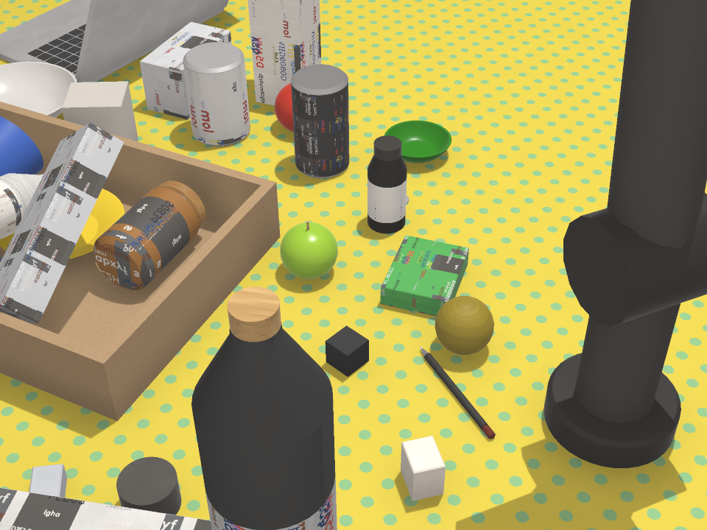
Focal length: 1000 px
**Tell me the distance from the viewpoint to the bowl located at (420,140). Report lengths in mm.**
1259

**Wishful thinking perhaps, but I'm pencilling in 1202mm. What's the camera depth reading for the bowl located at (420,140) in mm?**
1259

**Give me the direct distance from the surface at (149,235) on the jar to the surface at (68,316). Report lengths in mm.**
117

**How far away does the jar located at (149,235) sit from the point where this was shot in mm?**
1022

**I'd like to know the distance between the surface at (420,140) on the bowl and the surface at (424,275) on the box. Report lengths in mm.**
284

